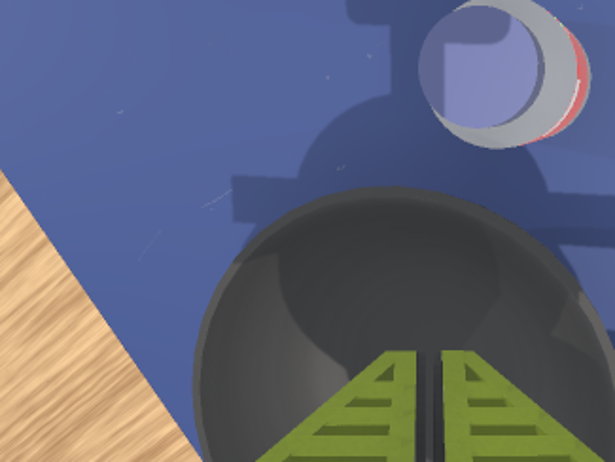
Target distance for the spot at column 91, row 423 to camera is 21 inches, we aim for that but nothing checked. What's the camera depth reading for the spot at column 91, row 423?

45.6 inches

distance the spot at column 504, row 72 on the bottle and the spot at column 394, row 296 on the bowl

5 inches

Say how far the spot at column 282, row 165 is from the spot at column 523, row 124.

5 inches

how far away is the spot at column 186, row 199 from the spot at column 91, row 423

35.3 inches

